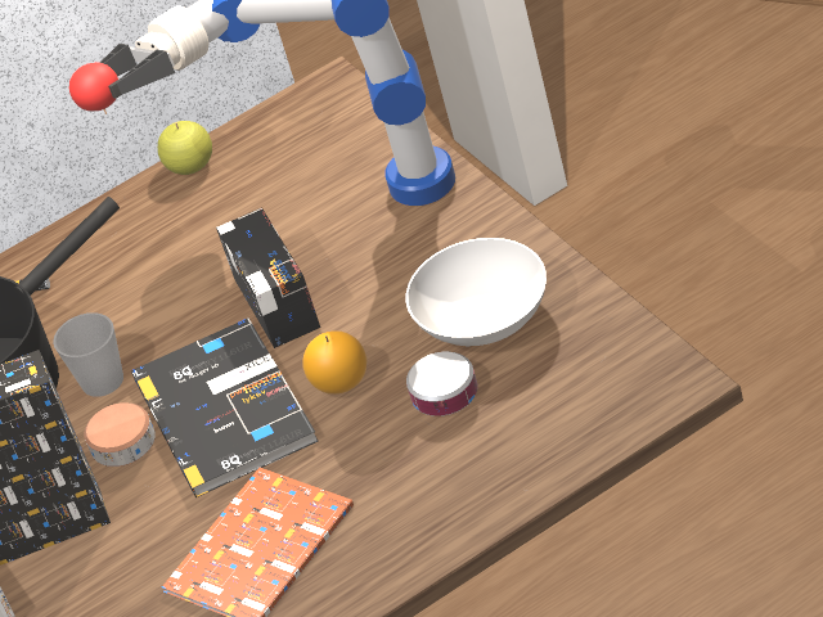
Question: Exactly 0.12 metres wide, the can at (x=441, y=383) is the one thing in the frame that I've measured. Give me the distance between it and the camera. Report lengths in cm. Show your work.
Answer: Physical span = 12.0 cm (as stated)
Edge pixels: (409, 394), (474, 373)
Apparent span = sqrt((474 - 409)^2 + (394 - 373)^2) = 68 px
Focal length ≈ 2700 px
Distance from the camera = focal length * physical span / apparent span = 2700 * 12.0 / 68 = 476.5 cm
